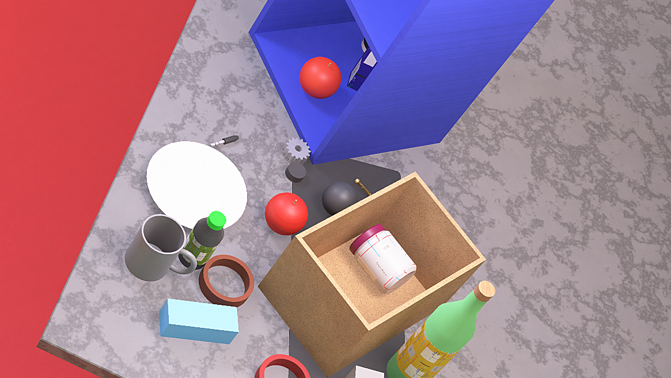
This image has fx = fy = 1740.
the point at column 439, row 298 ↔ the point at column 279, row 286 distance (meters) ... 0.29
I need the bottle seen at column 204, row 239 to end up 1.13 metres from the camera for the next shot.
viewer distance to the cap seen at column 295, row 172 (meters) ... 3.15
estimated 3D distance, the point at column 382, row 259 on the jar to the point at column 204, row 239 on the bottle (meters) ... 0.34
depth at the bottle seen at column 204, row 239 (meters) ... 2.89
